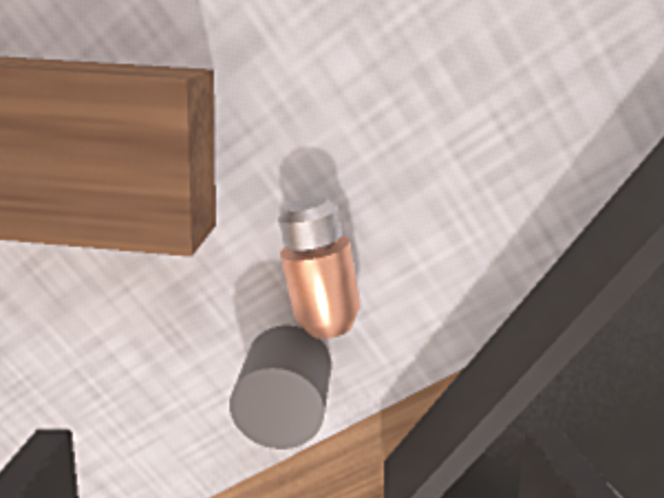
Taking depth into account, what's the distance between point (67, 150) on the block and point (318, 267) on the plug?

The distance from point (67, 150) on the block to point (318, 267) on the plug is 7.8 cm.

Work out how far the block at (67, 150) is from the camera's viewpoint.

The block at (67, 150) has a depth from the camera of 17.7 cm.

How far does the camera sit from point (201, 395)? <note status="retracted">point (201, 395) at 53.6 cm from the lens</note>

The camera sees point (201, 395) at a depth of 23.6 cm.

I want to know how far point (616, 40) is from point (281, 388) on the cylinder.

Going straight from point (281, 388) on the cylinder to point (616, 40) covers 13.8 cm.

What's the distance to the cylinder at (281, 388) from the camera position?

In camera coordinates, the cylinder at (281, 388) has a depth of 19.7 cm.

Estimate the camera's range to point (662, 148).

The camera sees point (662, 148) at a depth of 18.8 cm.

